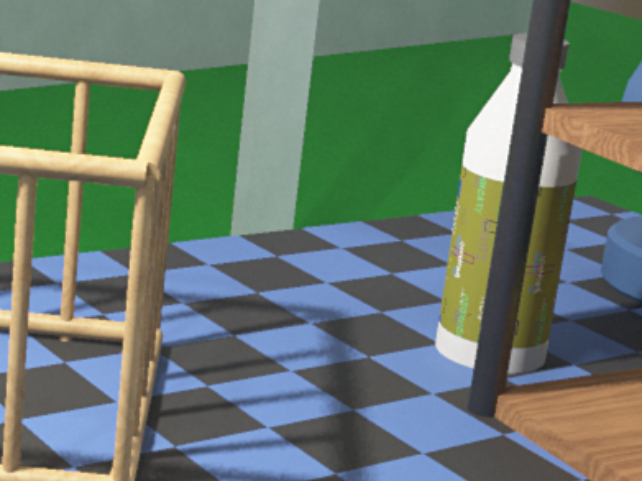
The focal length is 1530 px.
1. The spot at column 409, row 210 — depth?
Its depth is about 3.419m.
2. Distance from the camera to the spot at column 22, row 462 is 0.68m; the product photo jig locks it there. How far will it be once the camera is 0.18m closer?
Going by the figure you gave, it's 0.5m.
